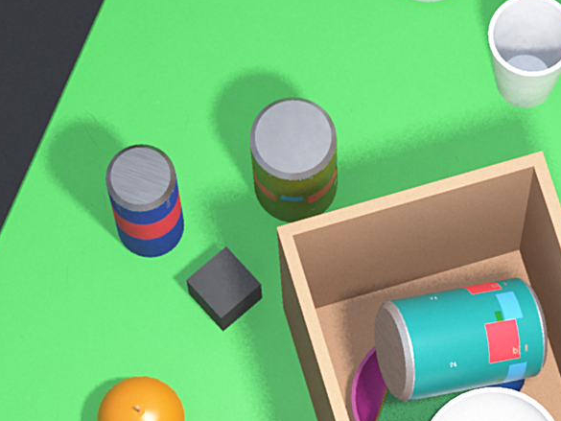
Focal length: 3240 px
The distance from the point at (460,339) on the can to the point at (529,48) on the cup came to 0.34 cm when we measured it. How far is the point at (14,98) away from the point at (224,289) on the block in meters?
0.9 meters
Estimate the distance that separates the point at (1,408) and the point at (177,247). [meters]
0.19 meters
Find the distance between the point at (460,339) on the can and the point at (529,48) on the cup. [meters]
0.34 cm can't be right. It looks like about 0.34 meters.
